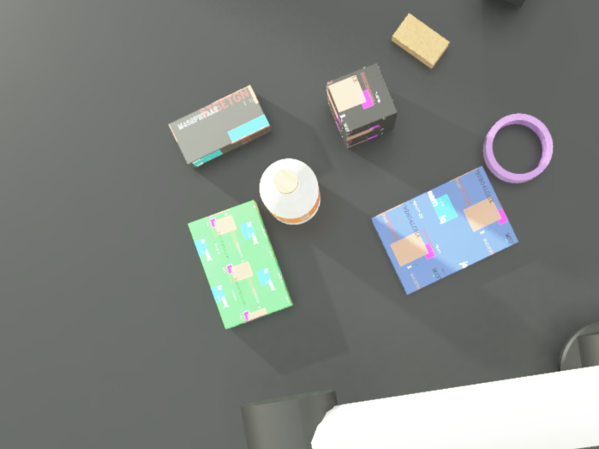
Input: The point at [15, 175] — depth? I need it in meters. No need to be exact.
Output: 2.3 metres
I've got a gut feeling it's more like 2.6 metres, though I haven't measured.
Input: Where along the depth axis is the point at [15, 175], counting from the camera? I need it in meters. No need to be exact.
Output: 2.3 metres
